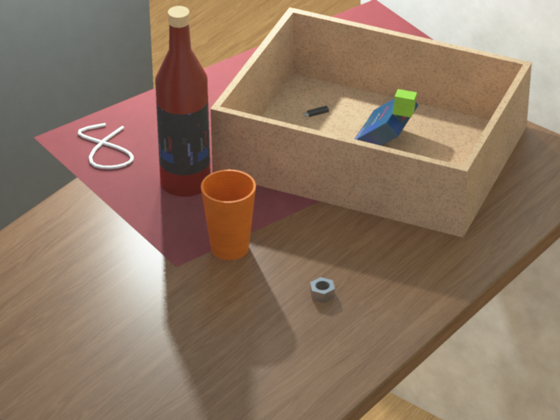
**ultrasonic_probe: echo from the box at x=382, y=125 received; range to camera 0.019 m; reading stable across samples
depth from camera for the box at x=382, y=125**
0.019 m can't be right. It looks like about 3.21 m.

